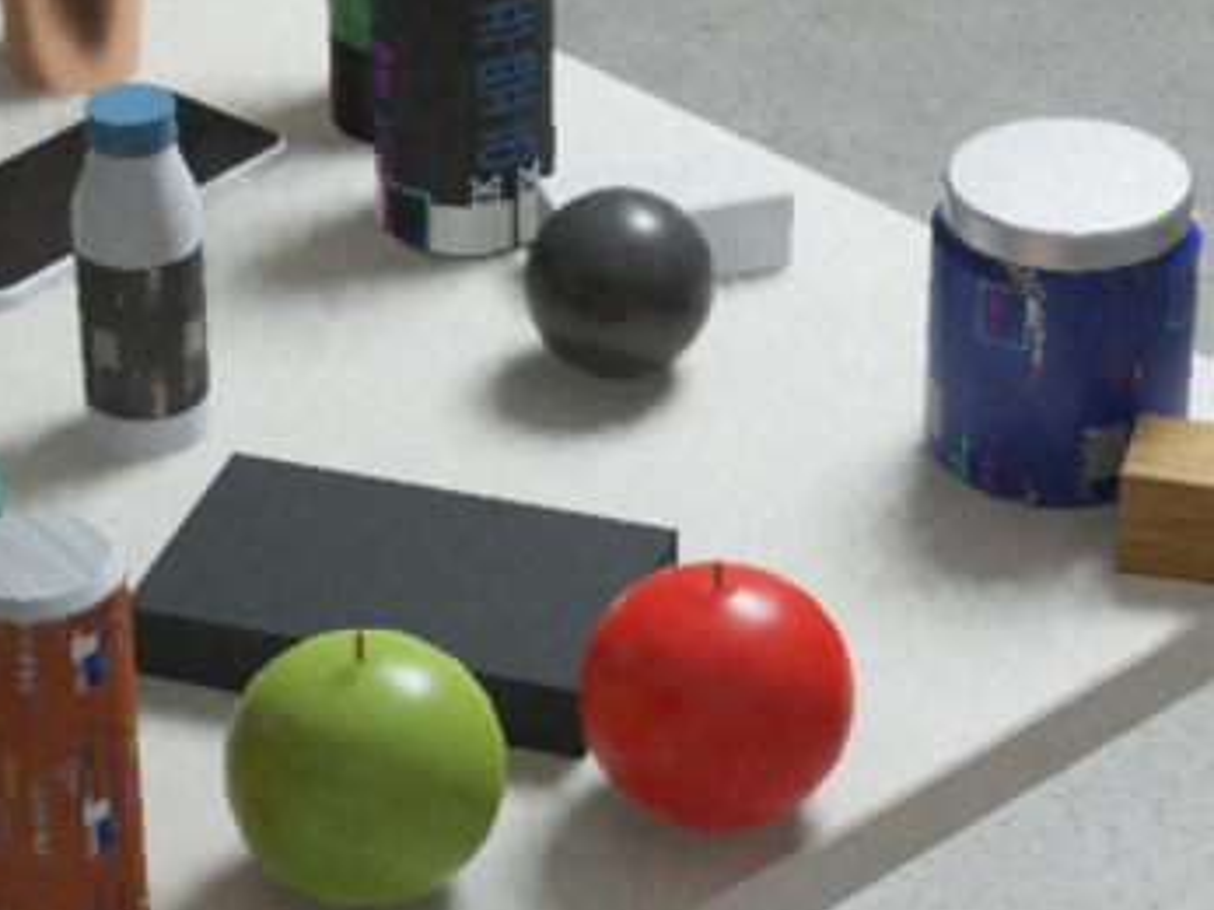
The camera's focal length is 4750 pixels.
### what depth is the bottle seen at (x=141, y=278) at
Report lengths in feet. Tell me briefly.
5.2 feet or so.

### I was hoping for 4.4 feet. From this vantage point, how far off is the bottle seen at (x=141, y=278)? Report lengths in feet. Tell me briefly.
About 5.2 feet from the camera.

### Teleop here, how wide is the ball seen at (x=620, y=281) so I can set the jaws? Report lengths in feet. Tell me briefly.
Around 0.2 feet across.

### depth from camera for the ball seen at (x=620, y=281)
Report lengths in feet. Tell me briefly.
Estimated at 5.3 feet.

